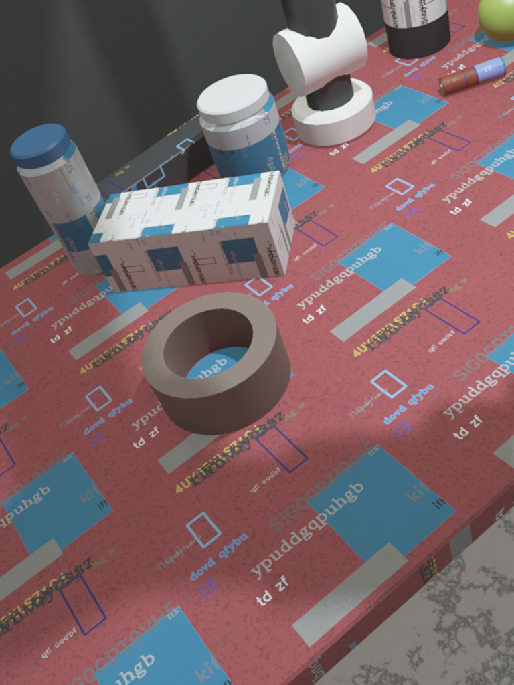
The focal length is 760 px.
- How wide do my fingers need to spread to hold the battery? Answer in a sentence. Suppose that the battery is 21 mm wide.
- It's 21 mm, as stated.
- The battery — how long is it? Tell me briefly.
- 74 mm.
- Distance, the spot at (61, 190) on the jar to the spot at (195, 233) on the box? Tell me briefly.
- Straight line: 139 mm.
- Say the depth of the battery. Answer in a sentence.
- It's 836 mm away.
